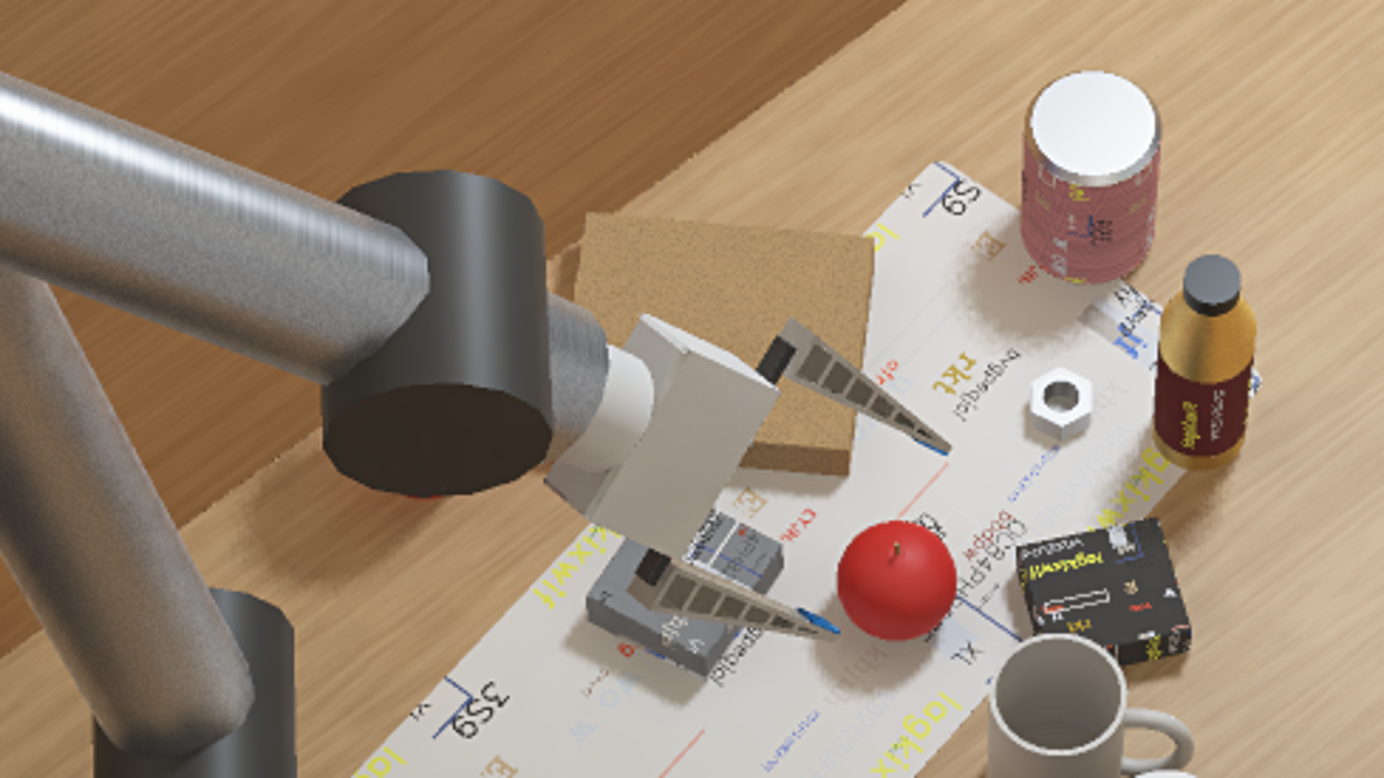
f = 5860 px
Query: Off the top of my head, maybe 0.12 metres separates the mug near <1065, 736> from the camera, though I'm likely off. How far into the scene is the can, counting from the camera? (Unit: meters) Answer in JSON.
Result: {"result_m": 3.12}
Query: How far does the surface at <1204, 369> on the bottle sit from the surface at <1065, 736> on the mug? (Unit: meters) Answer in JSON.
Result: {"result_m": 0.21}
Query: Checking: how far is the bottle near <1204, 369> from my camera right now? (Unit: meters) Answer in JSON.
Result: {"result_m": 3.07}
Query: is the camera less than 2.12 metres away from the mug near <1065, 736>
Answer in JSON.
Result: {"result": false}
